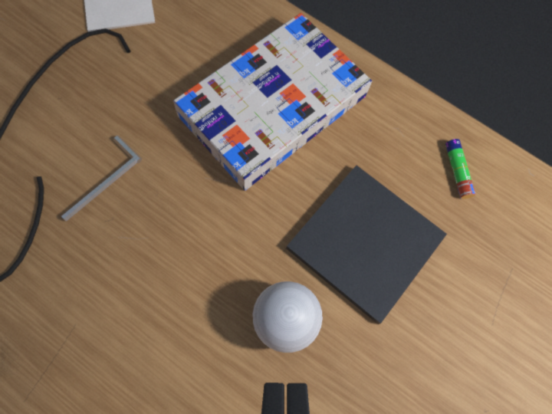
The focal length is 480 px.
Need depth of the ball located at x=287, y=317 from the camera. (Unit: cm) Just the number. 27.2
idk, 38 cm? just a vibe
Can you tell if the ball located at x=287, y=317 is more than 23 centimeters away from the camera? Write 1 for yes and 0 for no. 1
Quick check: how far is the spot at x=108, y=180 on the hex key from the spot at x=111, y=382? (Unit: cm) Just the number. 13.4
